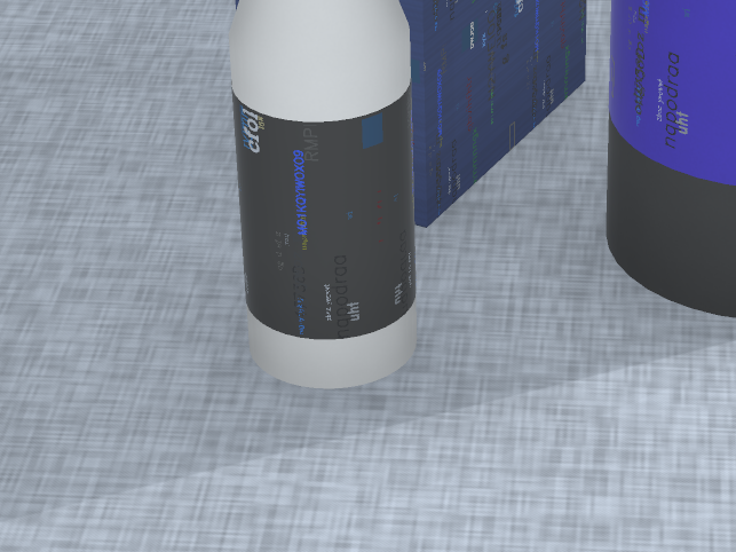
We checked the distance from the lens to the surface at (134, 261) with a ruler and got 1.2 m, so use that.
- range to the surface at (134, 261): 1.2 m
